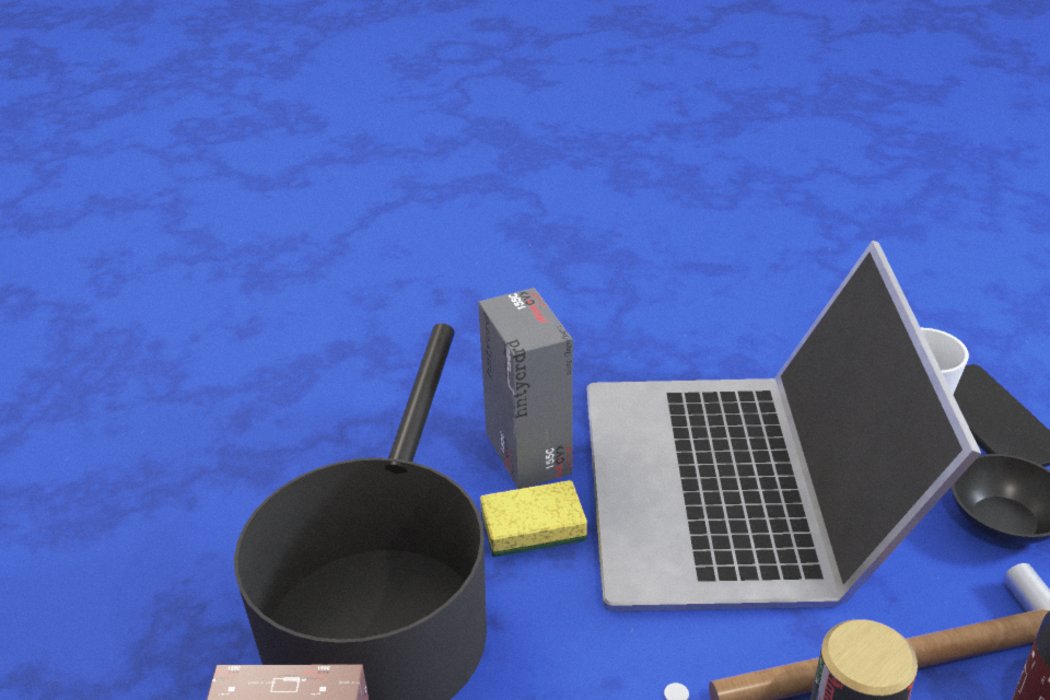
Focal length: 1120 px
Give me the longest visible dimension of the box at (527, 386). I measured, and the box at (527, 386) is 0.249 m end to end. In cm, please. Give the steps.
Actual size ≈ 24.9 cm (your figure)
Answer: 24.9 cm
